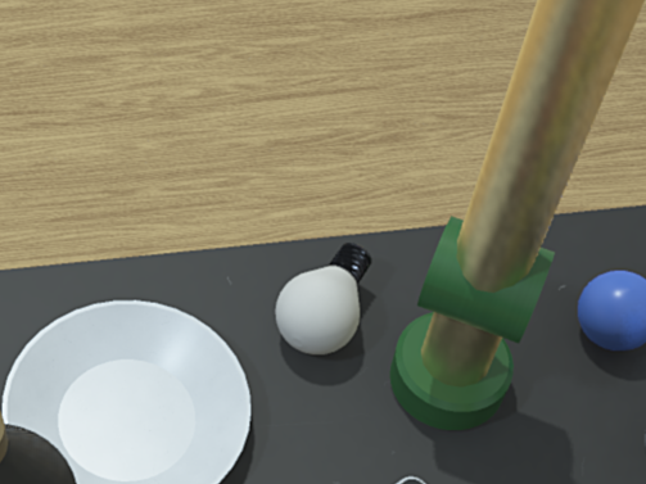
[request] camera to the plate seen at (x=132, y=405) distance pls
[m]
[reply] about 0.917 metres
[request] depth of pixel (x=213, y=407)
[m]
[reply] about 0.917 metres
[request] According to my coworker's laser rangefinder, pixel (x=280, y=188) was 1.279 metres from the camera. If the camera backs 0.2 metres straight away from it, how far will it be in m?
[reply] 1.479 metres
